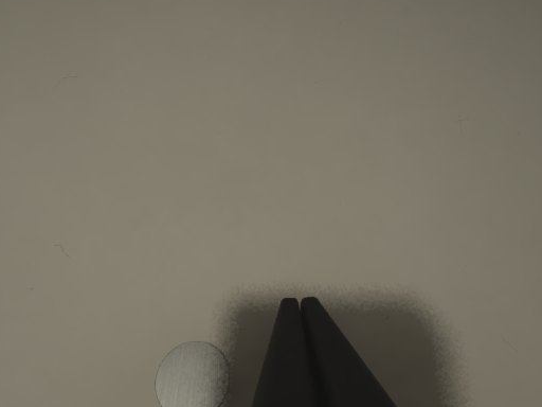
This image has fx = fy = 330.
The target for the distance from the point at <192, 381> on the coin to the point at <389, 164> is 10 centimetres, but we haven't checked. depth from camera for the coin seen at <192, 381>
Looks like 10.1 centimetres.

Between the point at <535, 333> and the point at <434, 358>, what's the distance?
roughly 4.3 centimetres

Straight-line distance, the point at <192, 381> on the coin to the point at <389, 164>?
The distance is about 13.4 centimetres.

